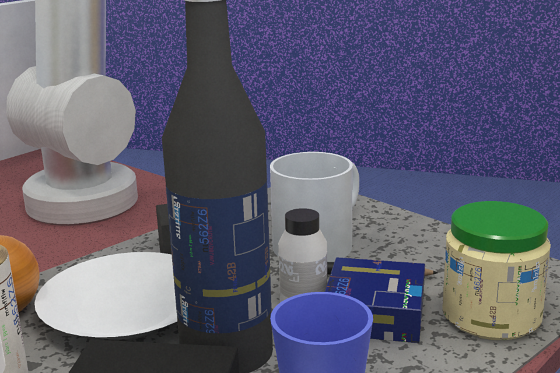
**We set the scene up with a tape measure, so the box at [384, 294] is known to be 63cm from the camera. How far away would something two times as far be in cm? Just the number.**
126

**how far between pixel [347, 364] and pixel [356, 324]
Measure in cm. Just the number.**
4.2

